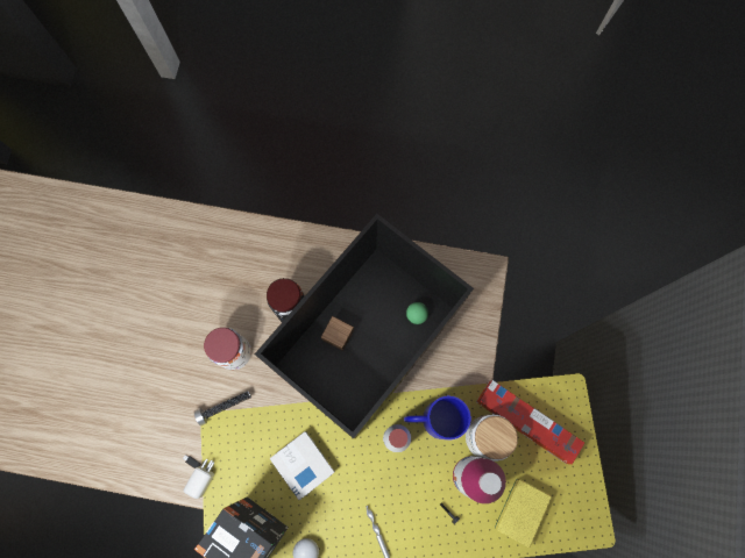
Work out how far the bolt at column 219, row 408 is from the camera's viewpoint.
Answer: I'd say 107.6 cm.
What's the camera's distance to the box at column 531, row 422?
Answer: That's 105.7 cm.
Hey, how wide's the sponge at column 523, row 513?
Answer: About 6.5 cm across.
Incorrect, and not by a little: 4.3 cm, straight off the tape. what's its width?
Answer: It's 4.3 cm, as stated.
